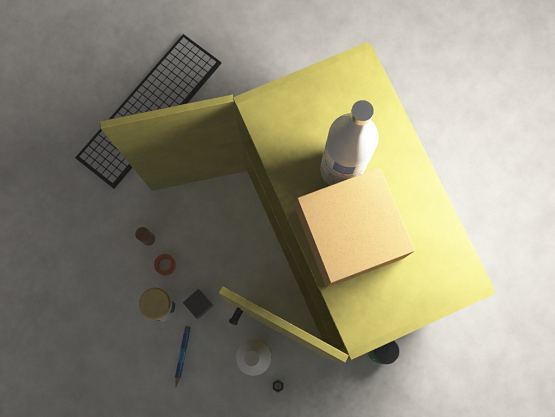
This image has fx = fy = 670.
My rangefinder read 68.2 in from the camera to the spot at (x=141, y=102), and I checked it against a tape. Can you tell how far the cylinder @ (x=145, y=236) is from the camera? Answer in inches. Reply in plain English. Seen from the camera, the cylinder @ (x=145, y=236) lies at a depth of 62.9 in.
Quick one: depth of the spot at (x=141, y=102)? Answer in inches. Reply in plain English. Seen from the camera, the spot at (x=141, y=102) lies at a depth of 68.2 in.
